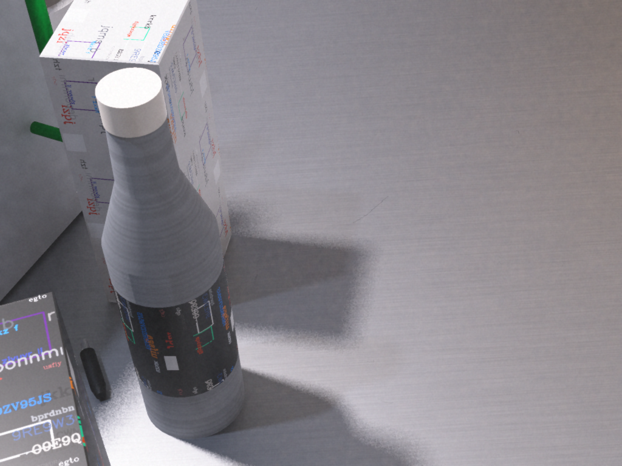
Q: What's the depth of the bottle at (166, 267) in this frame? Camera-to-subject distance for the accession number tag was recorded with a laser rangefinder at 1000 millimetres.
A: I'd estimate 531 millimetres.
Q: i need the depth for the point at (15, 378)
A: The point at (15, 378) sits about 462 millimetres away.
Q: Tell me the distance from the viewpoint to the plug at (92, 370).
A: It's roughly 658 millimetres from the lens.
